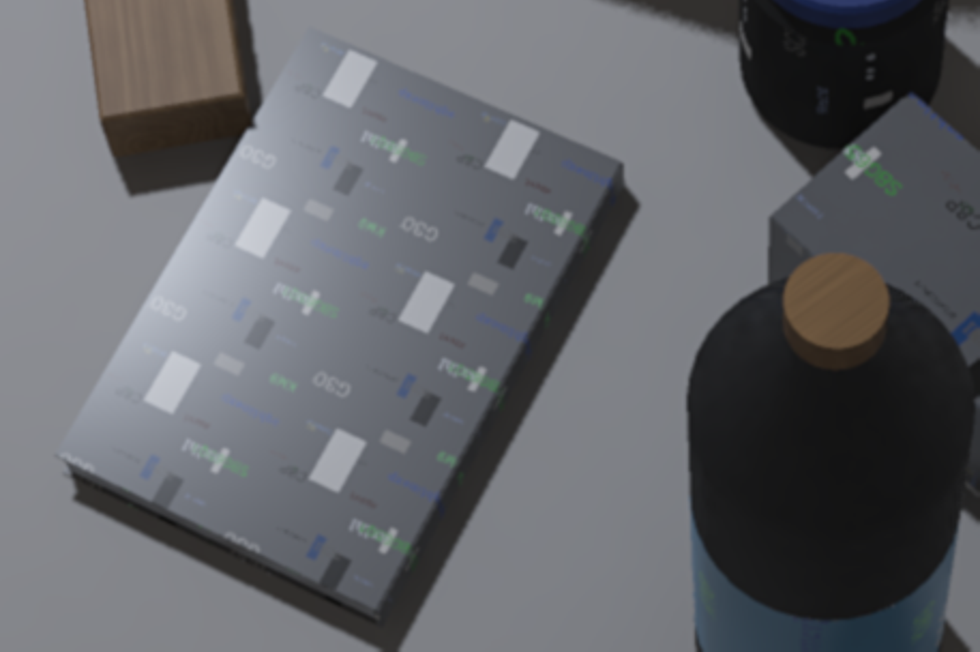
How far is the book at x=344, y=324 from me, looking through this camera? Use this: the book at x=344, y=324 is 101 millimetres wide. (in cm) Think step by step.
True size ~ 10.1 cm (your figure)
Edge pixels: (188, 233), (502, 405)
Size in pixels = sqrt((502 - 188)**2 + (405 - 233)**2) = 358 px
Focal length ~ 3640 px
Distance from the camera = focal length * true size / size in pixels = 3640 * 10.1 / 358 = 102.7 cm
